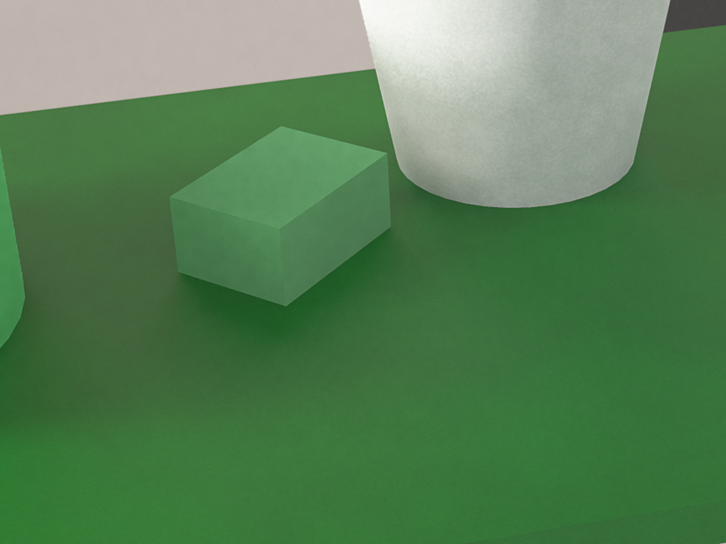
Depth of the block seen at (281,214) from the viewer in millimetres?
Approximately 393 mm.
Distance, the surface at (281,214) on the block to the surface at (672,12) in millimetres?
About 527 mm.
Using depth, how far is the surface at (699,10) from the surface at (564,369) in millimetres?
approx 523 mm
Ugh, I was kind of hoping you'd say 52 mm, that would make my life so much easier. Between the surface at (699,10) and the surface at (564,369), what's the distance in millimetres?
About 523 mm, straight-line.
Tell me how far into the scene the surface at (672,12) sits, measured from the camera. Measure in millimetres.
Looks like 874 mm.
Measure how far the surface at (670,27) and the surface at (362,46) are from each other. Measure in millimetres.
Roughly 2189 mm in a straight line.
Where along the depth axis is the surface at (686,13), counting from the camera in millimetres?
The camera is 863 mm from the surface at (686,13).
